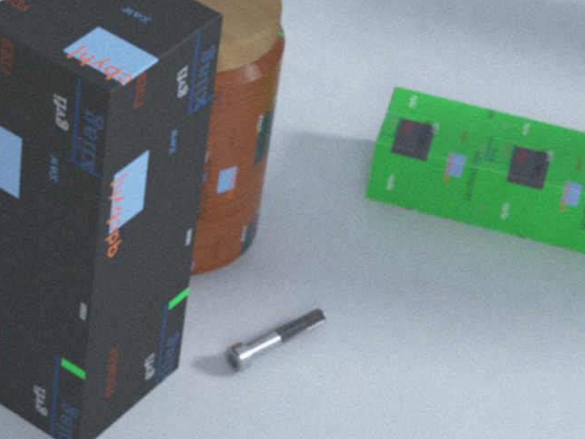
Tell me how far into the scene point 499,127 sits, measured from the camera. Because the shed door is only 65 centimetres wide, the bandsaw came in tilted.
107 centimetres.
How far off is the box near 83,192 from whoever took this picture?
83 centimetres.
